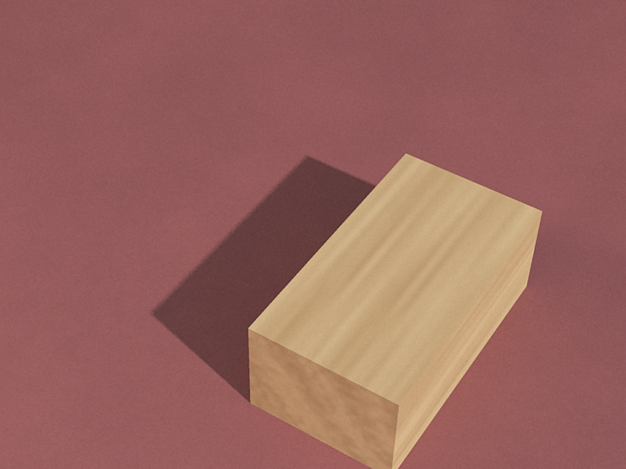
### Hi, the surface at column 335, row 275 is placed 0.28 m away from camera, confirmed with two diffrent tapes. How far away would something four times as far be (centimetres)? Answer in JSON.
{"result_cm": 112}

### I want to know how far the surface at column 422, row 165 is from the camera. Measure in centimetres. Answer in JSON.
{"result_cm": 30.7}

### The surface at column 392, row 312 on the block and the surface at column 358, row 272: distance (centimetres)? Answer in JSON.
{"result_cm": 1.4}

